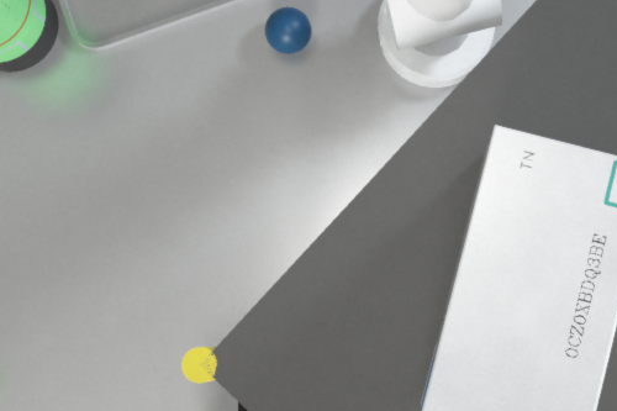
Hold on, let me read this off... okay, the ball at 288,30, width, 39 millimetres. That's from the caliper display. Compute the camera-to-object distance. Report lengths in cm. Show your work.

True span ≈ 3.9 cm (from the question)
Endpoints: (271, 14), (304, 46)
Span in pixels = √((304 − 271)² + (46 − 14)²) = 46 px
Focal length ≈ 1220 px
Depth = focal length × true span / span in pixels = 1220 × 3.9 / 46 = 103.4 cm
